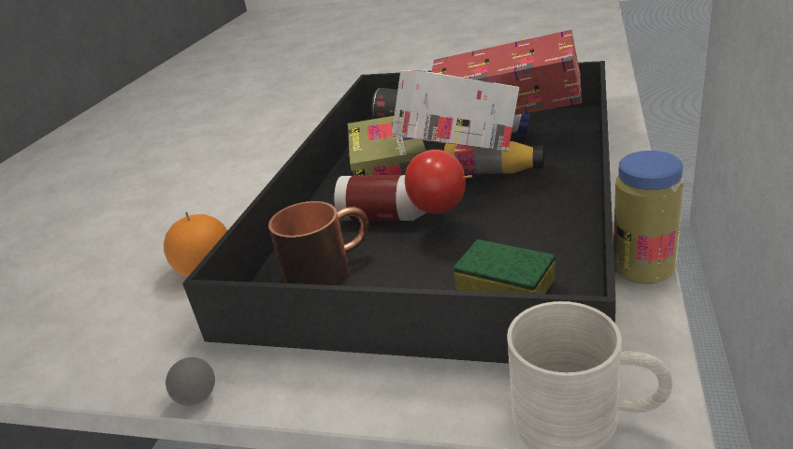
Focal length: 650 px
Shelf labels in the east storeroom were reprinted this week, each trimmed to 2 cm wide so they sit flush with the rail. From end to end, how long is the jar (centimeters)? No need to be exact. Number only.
13
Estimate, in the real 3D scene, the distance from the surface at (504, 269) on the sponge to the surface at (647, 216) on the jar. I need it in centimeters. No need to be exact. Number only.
14
